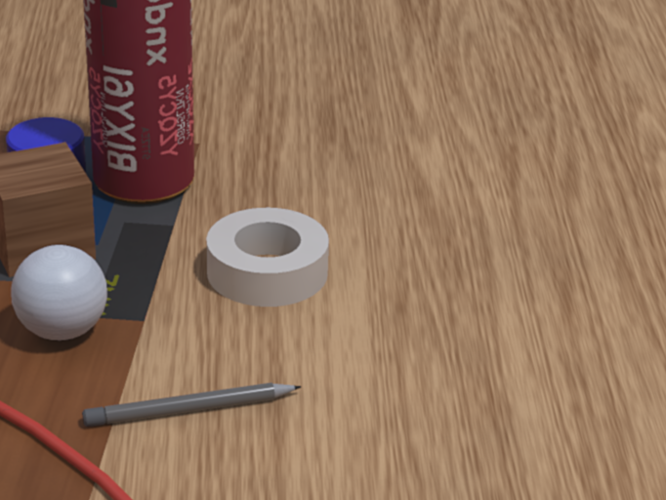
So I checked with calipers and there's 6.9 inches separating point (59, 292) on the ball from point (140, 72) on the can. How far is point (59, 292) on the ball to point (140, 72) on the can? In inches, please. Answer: 6.9
